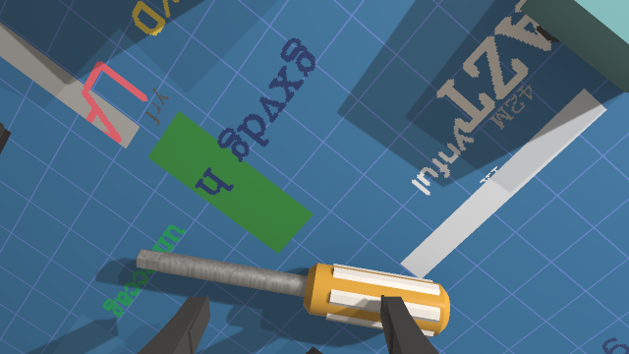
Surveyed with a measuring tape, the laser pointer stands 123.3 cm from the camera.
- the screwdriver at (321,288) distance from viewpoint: 15 cm
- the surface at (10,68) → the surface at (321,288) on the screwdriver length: 15 cm
